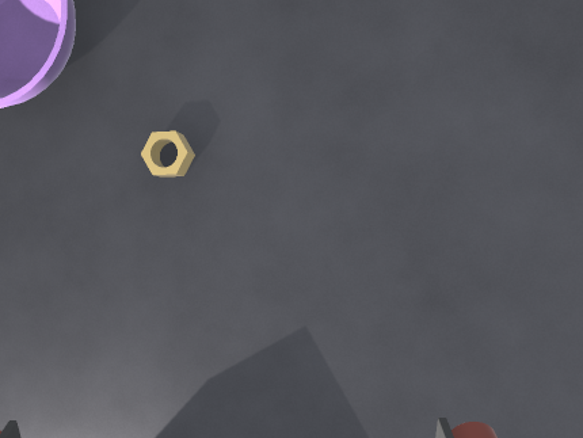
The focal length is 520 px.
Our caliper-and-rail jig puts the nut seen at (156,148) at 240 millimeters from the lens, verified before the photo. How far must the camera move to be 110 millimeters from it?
130 millimeters
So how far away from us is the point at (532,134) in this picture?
219 millimeters
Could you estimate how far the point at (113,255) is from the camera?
248 millimeters
